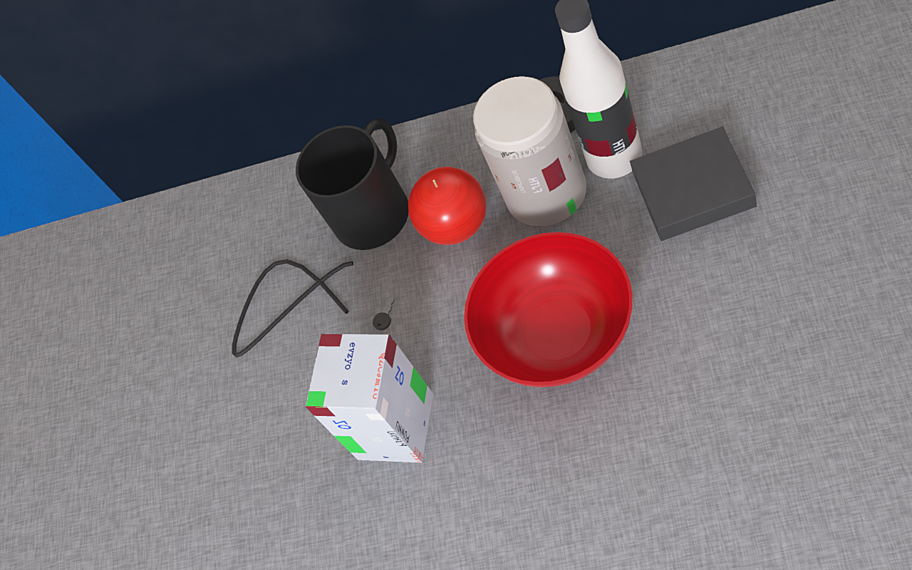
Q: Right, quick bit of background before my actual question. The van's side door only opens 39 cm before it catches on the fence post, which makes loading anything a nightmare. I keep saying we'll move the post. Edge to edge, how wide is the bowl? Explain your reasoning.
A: Distance ≈ 111.4 cm
Opposite edges: (464, 309), (631, 309)
Size in the image = 631 - 464 = 167 px
Focal length ≈ 1160 px
Actual size = distance · size in the image / focal length = 111.4 · 167 / 1160 = 16.0 cm
